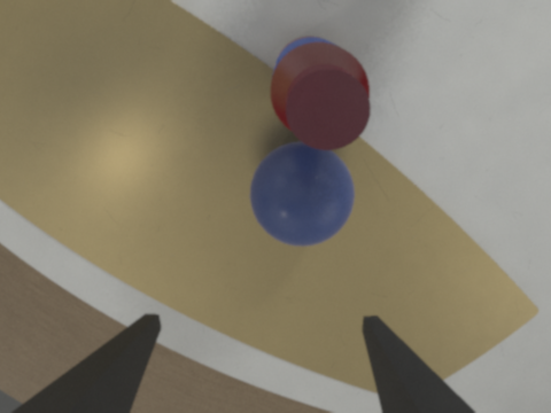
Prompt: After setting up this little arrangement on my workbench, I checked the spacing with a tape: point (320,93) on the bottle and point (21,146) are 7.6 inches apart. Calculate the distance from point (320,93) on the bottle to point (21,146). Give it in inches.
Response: 7.6

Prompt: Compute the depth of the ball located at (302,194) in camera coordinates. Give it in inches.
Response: 5.2

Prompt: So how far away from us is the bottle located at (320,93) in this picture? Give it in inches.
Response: 3.3

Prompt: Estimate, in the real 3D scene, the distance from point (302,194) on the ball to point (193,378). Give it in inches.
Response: 63.2

